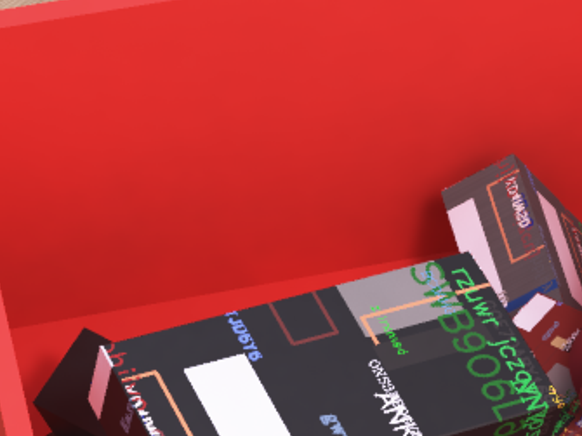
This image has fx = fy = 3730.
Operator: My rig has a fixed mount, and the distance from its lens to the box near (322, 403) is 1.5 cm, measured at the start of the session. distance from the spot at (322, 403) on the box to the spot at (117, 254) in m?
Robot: approx. 0.25 meters
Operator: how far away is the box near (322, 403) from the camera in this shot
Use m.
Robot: It looks closer to 1.5 meters, so I'd double-check that 1.5 cm.
